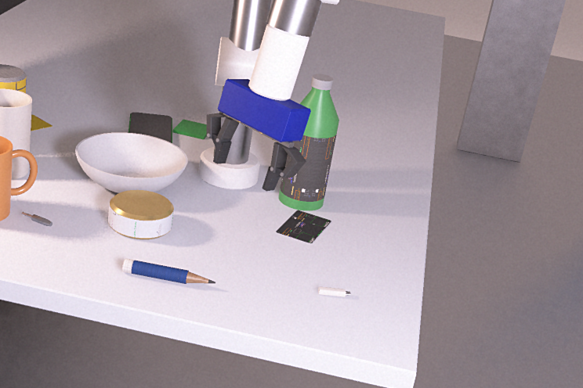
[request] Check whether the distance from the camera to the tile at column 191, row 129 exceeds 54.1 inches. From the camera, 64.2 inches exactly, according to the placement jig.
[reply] Yes
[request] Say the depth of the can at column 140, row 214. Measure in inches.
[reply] 50
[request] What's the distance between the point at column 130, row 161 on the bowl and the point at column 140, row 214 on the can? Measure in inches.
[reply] 8.4
